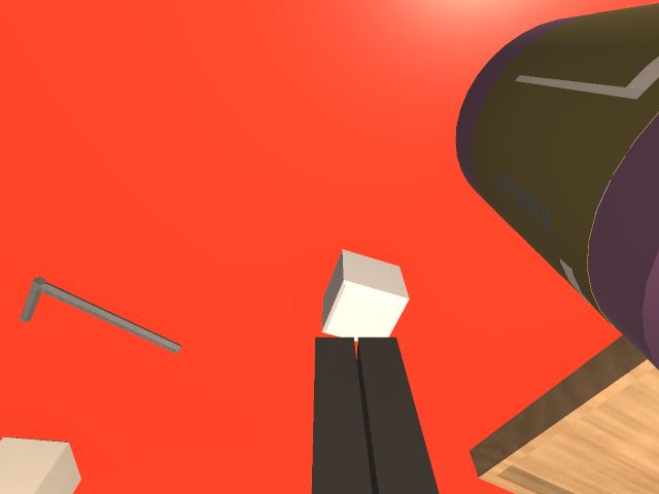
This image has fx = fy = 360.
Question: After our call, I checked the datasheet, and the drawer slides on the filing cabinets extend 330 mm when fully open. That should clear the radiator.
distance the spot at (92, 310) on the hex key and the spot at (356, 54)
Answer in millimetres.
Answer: 131 mm

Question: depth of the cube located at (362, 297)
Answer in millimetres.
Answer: 112 mm

